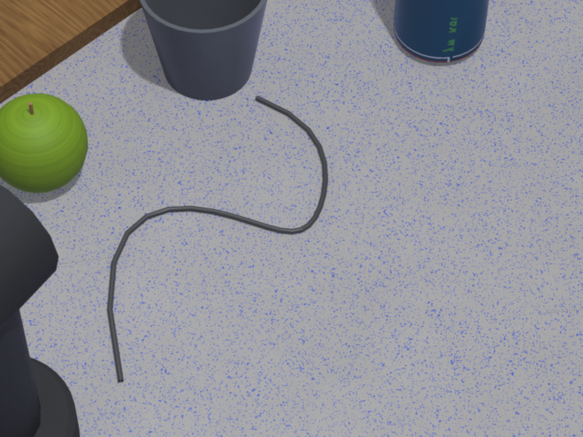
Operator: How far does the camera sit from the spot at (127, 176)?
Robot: 119.8cm.
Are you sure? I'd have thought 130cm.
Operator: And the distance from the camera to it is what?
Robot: 119.8cm.
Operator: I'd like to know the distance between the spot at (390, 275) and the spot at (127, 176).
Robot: 19.4cm.
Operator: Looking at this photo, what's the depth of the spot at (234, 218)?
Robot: 117.4cm.
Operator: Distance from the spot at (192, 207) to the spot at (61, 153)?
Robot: 9.5cm.
